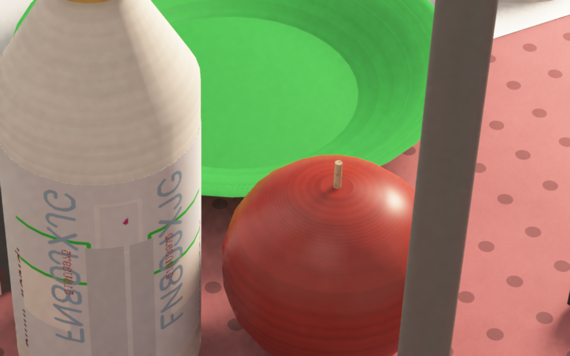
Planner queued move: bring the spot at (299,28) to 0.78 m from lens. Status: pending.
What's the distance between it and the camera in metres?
About 0.737 m.

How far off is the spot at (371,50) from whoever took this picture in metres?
The depth is 0.719 m.

